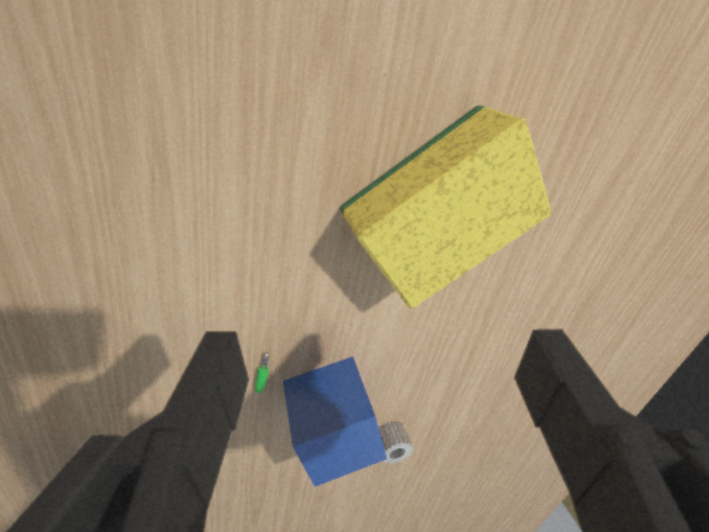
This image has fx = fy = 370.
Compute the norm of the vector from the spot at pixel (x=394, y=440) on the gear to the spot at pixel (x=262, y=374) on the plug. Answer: ~14 centimeters
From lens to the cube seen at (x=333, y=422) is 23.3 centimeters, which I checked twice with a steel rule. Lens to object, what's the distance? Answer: That's 23.3 centimeters.
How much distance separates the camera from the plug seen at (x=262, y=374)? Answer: The camera is 25.1 centimeters from the plug seen at (x=262, y=374).
